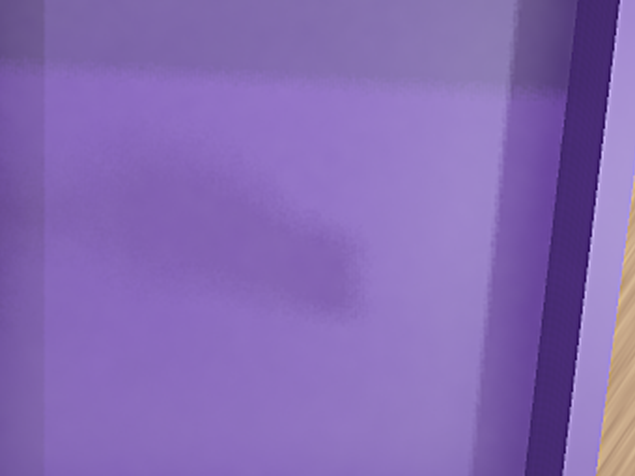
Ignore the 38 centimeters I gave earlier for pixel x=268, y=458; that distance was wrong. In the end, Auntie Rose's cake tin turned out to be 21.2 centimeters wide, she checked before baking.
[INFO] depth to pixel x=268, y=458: 18.4 centimeters
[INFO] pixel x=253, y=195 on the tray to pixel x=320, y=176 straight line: 1.2 centimeters
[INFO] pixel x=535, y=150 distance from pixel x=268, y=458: 7.5 centimeters
